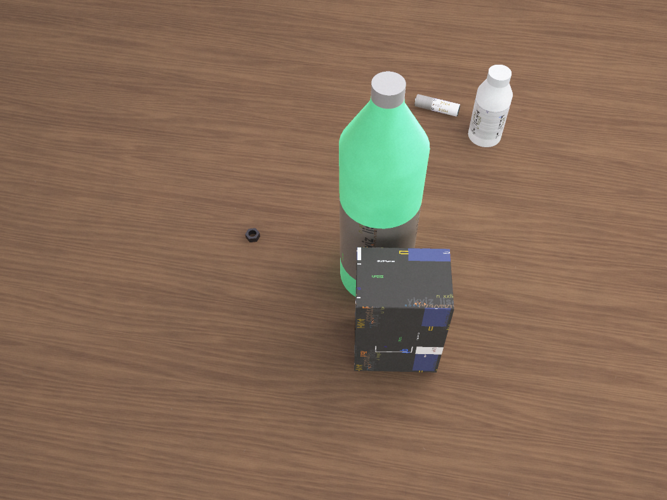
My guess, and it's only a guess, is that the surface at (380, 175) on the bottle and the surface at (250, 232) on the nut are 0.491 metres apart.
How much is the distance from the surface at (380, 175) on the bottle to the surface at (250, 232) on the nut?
about 0.296 metres
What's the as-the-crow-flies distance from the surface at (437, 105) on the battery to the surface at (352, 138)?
about 0.395 metres
